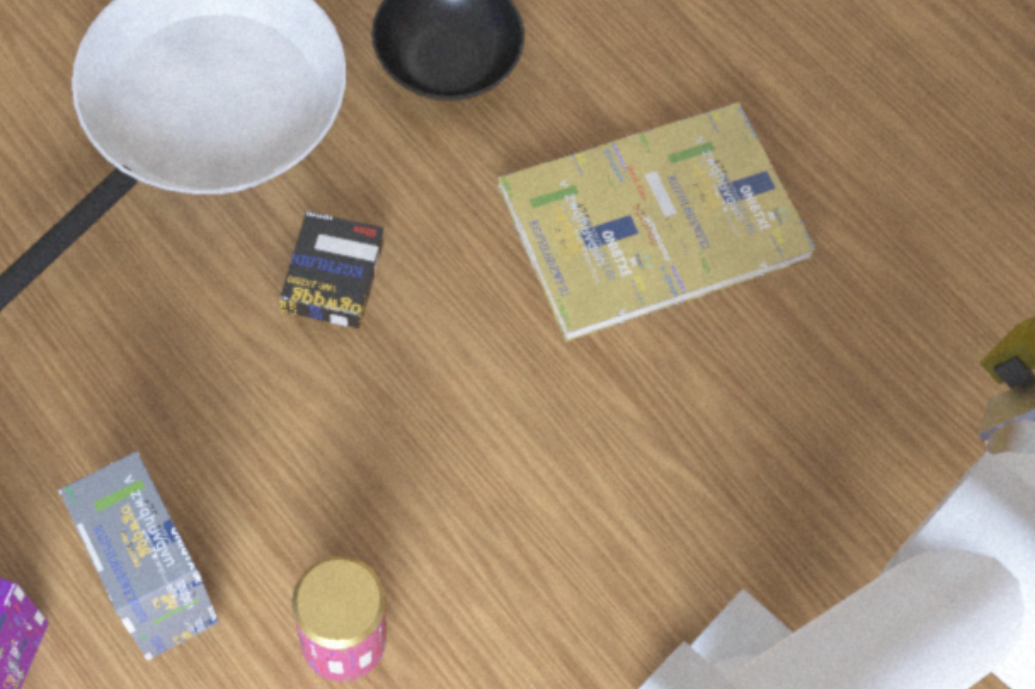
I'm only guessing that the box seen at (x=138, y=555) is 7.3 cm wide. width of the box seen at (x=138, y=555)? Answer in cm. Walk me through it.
Distance from the camera ≈ 110.3 cm
Edge pixels: (100, 576), (179, 536)
Size in pixels = √((179 − 100)² + (576 − 536)²) = 89 px
Focal length ≈ 1590 px
Actual size = distance from the camera × size in pixels / focal length = 110.3 × 89 / 1590 = 6.2 cm
